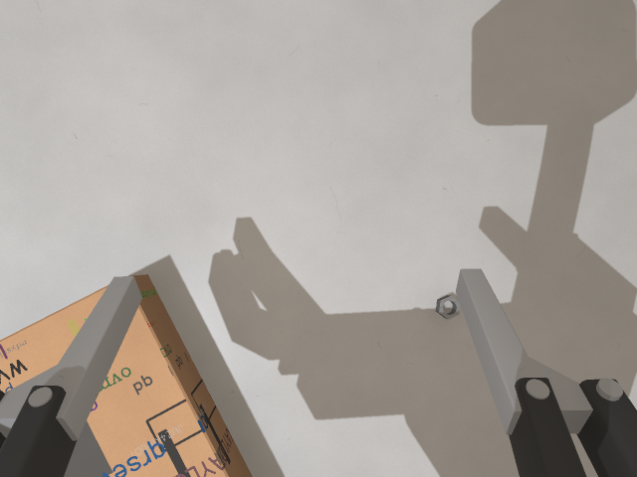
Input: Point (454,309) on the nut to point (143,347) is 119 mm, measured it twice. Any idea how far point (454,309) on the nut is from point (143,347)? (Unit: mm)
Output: 119 mm.
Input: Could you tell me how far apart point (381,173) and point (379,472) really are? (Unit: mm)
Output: 122 mm.
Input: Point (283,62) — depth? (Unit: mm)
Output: 183 mm.
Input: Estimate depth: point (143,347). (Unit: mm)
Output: 148 mm.
